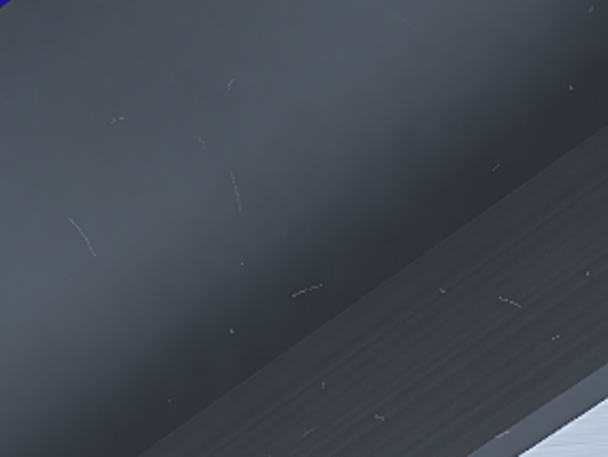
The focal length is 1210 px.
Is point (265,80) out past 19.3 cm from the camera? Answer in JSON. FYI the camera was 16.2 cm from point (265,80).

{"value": false}

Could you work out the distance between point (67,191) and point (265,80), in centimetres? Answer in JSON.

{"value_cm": 3.1}

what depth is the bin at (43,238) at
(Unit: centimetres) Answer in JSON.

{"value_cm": 16.5}

